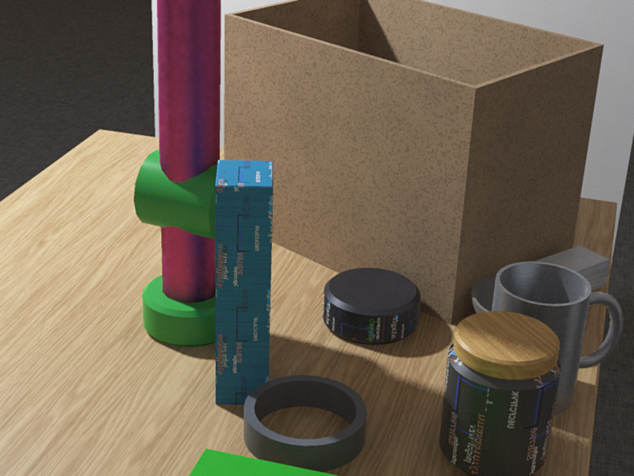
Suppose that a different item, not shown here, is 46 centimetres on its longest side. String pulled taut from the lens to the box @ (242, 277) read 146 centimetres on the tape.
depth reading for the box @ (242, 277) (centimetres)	146
